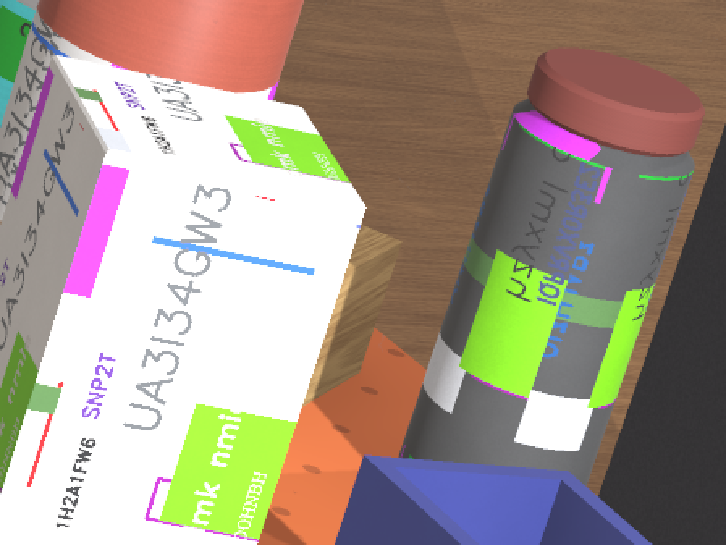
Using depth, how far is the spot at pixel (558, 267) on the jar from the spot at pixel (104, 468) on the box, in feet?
1.2 ft
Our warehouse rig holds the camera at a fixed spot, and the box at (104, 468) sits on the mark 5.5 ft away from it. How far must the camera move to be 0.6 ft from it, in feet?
4.9 ft
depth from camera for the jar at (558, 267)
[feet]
6.6 ft
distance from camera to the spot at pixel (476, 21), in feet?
16 ft
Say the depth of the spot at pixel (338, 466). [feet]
6.8 ft
